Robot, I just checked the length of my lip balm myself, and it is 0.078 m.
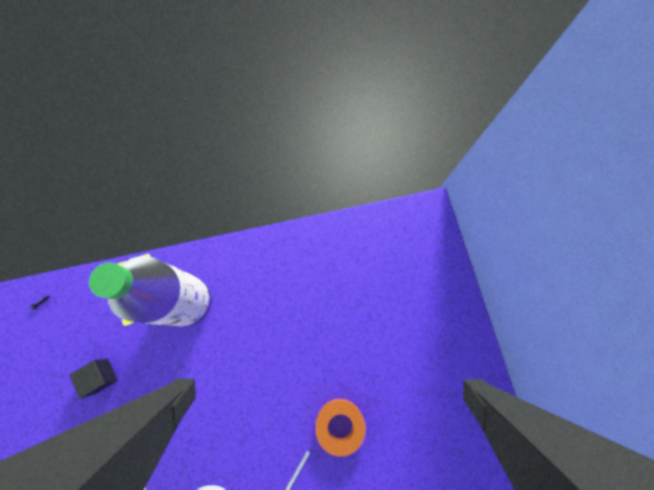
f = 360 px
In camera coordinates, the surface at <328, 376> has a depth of 0.471 m.
